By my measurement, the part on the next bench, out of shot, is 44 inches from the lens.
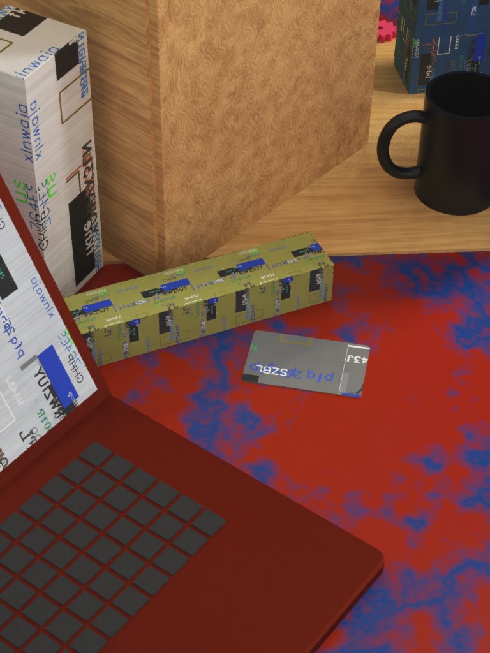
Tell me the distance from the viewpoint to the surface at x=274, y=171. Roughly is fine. 44 inches or so.
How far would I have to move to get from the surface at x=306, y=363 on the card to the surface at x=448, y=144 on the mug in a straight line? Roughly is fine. roughly 9 inches
